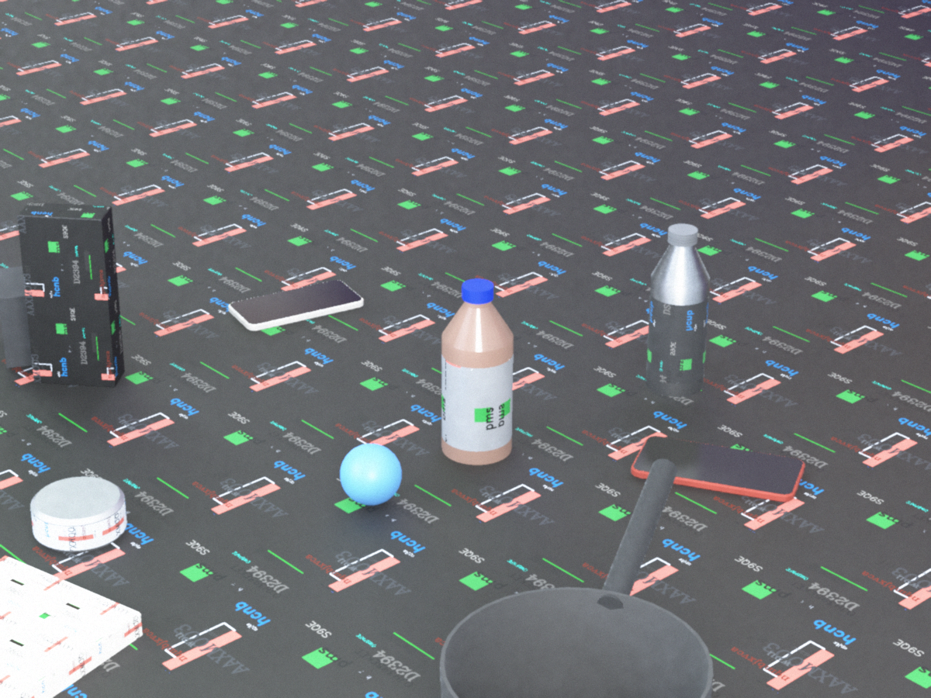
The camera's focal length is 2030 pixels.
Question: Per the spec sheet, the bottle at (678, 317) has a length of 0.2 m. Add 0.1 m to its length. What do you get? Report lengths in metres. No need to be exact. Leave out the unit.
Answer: 0.3

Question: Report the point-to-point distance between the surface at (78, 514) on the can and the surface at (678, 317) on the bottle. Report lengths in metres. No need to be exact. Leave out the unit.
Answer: 0.7

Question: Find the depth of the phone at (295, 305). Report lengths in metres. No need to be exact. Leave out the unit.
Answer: 2.5

